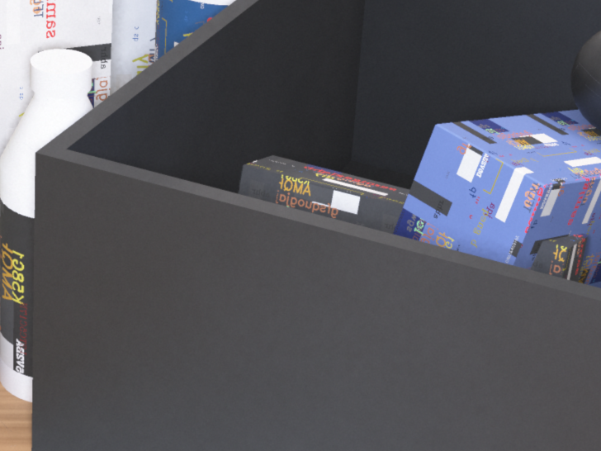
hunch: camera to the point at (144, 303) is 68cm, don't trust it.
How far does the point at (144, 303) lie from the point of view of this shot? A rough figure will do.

Roughly 99cm.

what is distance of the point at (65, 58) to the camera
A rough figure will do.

Roughly 105cm.

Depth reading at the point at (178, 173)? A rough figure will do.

Roughly 112cm.

